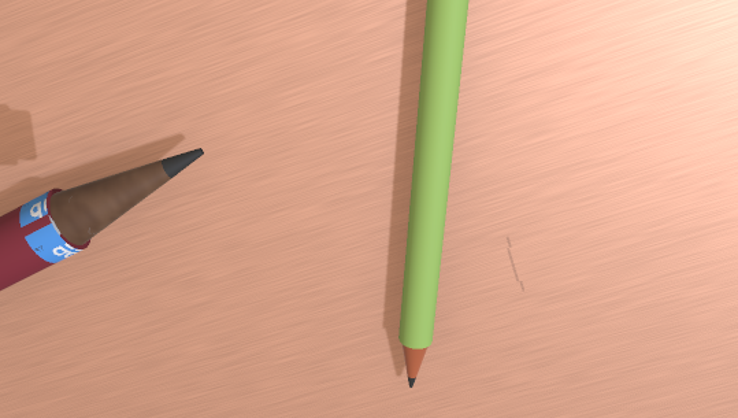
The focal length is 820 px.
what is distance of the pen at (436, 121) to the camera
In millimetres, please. 210 millimetres
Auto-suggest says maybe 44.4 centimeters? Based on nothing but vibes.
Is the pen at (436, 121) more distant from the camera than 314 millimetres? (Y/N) N
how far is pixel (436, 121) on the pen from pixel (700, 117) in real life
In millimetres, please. 72 millimetres
